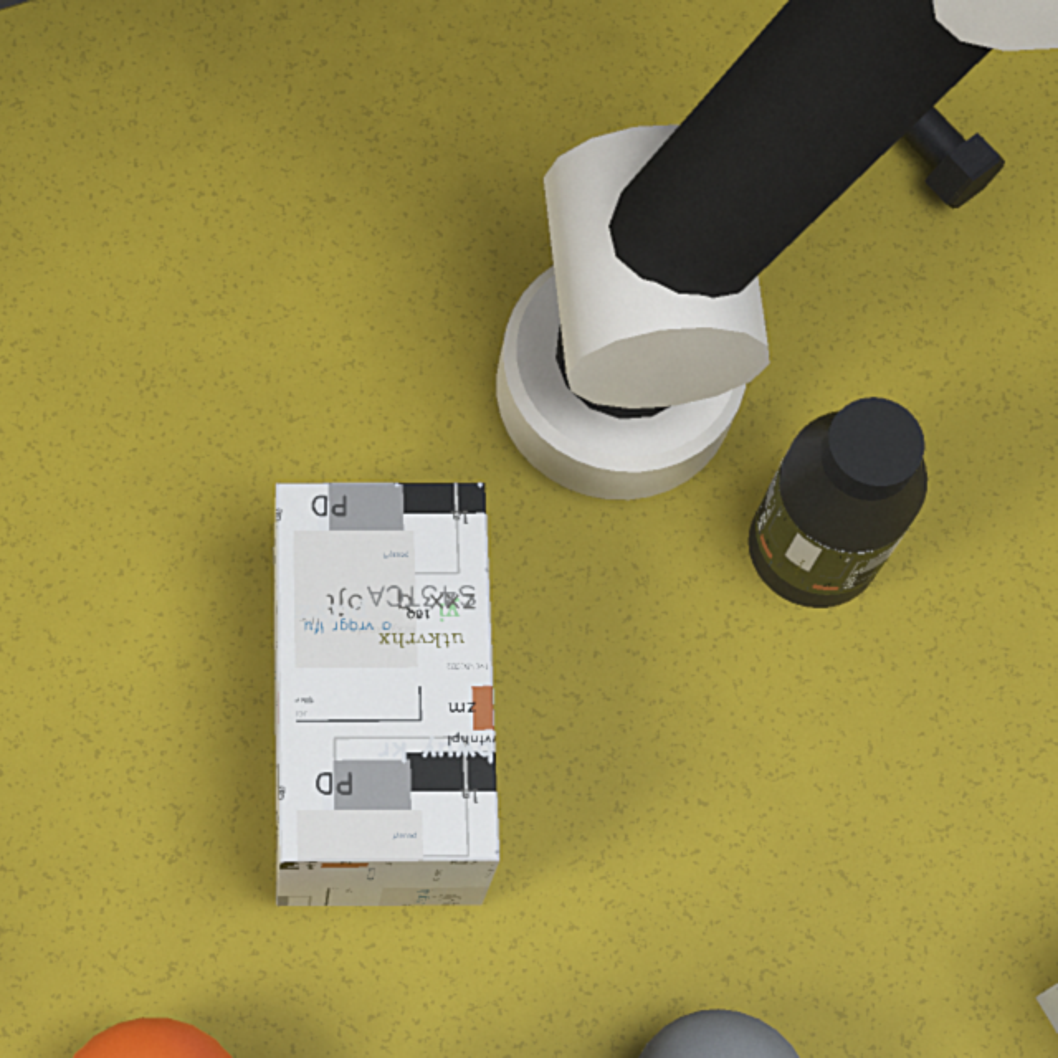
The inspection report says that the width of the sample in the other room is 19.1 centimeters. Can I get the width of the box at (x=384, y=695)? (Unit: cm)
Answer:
6.7 centimeters.
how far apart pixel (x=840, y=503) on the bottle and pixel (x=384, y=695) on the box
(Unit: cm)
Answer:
15.7 centimeters.
